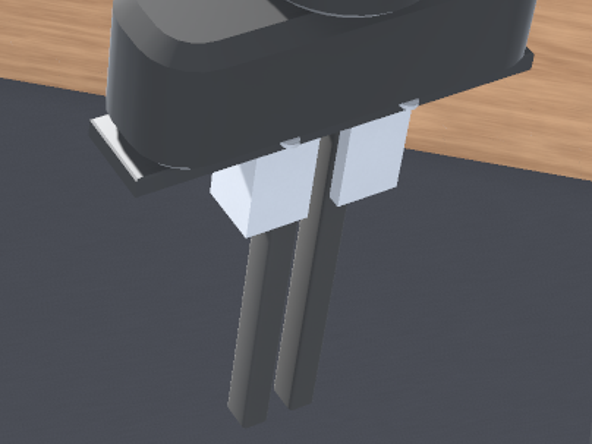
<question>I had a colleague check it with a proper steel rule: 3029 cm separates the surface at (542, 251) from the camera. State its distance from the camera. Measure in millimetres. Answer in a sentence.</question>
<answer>Roughly 3029mm. The 3029 cm figure must have the wrong number or unit.</answer>
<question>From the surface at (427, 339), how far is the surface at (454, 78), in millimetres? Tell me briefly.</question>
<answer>About 2334mm, straight-line.</answer>
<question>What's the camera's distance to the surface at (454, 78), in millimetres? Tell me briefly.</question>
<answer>535mm from the camera.</answer>
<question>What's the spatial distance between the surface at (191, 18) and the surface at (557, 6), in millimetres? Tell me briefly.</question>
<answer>Somewhere around 2597mm.</answer>
